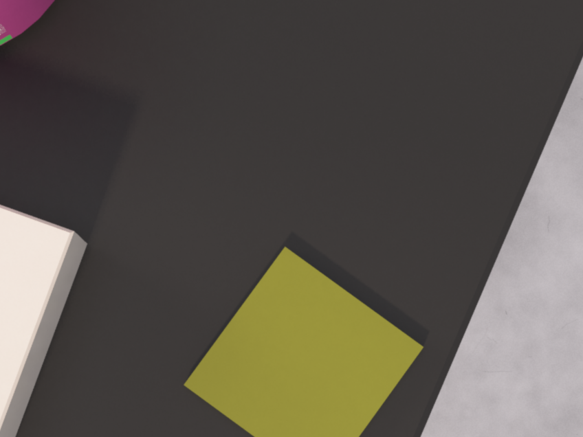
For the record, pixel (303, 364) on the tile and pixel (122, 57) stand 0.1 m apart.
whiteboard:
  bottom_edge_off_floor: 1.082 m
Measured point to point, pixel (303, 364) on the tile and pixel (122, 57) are 0.1 m apart.
